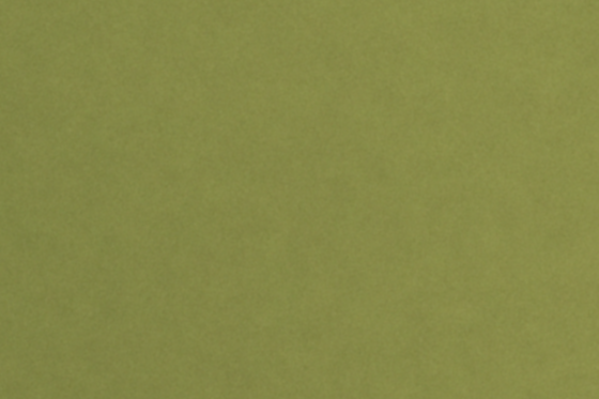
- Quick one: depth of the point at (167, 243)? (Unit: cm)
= 25
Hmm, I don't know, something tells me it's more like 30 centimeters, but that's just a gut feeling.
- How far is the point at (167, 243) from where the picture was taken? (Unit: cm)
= 25
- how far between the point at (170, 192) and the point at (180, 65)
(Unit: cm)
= 1
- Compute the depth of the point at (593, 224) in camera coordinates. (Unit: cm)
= 22
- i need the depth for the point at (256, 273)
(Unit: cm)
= 24
